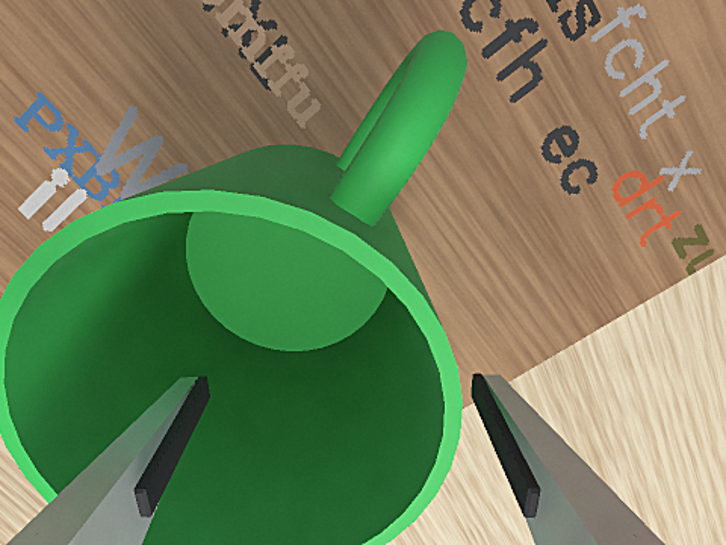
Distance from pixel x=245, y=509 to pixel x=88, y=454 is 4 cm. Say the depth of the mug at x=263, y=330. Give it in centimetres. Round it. 17 cm
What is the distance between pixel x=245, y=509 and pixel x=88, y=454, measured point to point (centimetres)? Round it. 4 cm
